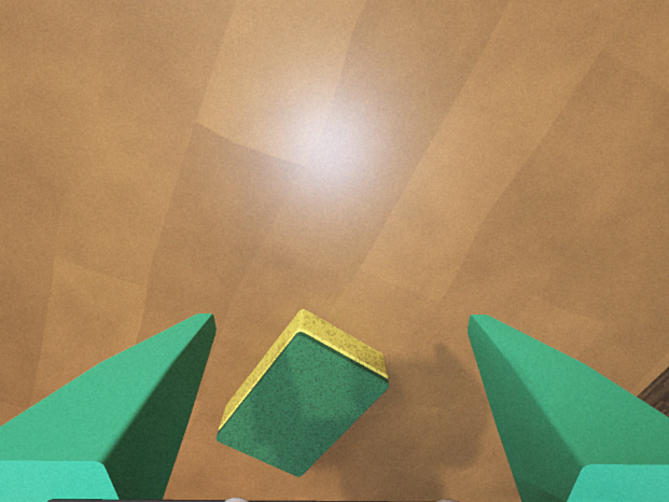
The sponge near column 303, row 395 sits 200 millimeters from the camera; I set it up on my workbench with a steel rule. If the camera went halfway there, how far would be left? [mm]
100
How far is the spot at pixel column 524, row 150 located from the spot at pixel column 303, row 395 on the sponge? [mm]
158
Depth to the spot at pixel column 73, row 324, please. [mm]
212
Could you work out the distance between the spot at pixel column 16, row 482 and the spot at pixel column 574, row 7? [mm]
213
